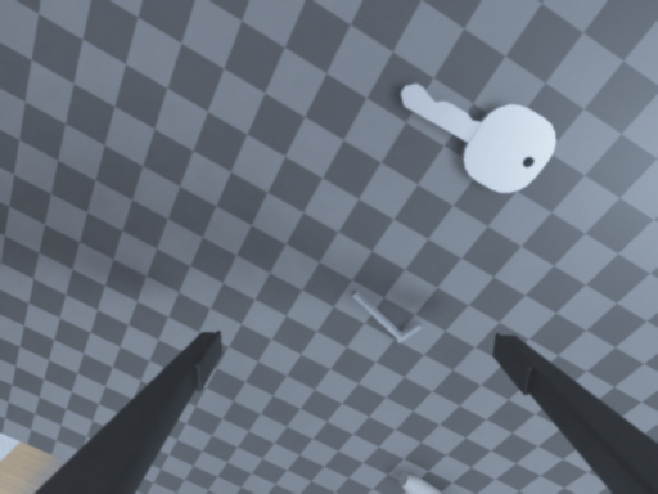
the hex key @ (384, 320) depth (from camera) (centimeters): 15.6
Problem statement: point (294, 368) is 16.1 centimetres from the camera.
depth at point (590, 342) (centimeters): 14
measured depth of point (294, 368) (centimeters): 16.1
